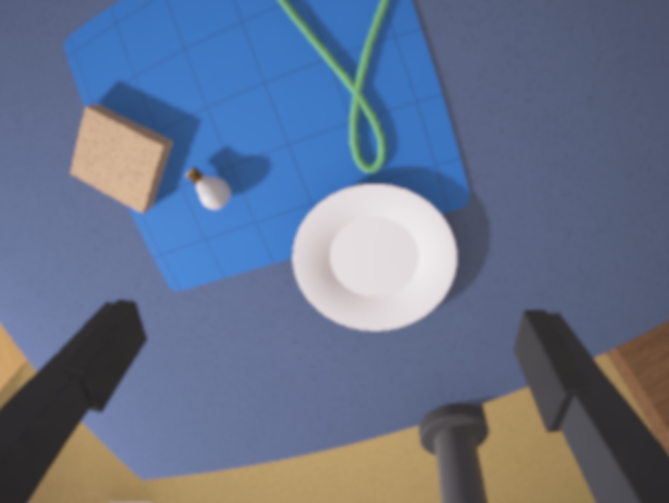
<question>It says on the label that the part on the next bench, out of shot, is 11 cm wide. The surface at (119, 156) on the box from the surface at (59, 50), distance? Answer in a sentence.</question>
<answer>Taking depth into account, the surface at (119, 156) on the box and the surface at (59, 50) are 14.5 cm apart.</answer>
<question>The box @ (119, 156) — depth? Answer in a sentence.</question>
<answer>The depth of the box @ (119, 156) is 35.8 cm.</answer>
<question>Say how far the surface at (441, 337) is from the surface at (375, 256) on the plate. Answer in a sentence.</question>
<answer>The segment joining the surface at (375, 256) on the plate and the surface at (441, 337) has a length of 12.5 cm.</answer>
